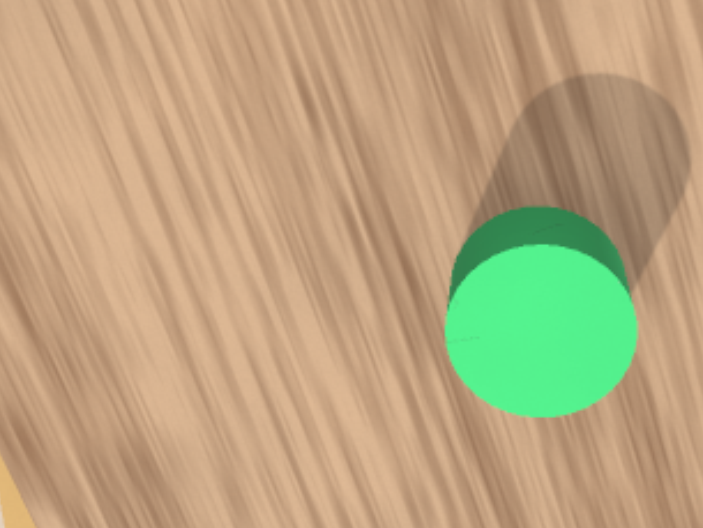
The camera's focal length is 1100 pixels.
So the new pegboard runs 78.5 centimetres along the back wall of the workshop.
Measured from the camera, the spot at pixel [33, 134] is 21.1 centimetres away.
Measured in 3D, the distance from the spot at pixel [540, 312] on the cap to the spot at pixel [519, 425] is 3.9 centimetres.
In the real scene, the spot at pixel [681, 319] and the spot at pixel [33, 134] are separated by 12.7 centimetres, point to point.
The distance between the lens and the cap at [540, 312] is 19.1 centimetres.
